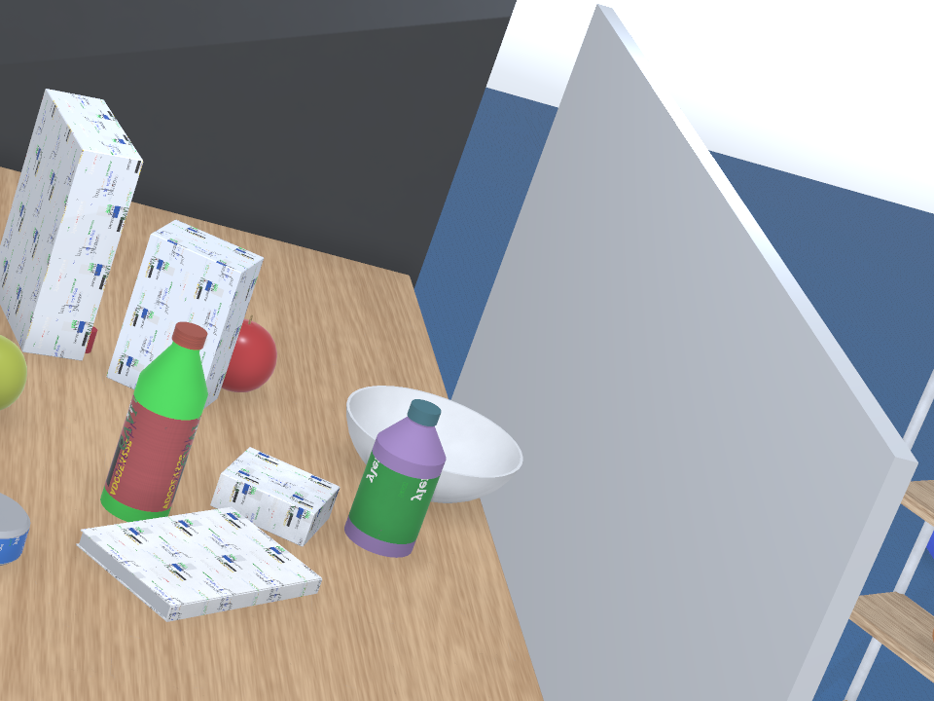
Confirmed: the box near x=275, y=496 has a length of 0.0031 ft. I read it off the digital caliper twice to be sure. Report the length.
0.0031 ft can't be right. It looks like about 0.4 ft.
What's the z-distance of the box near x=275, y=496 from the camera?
Around 7.9 ft
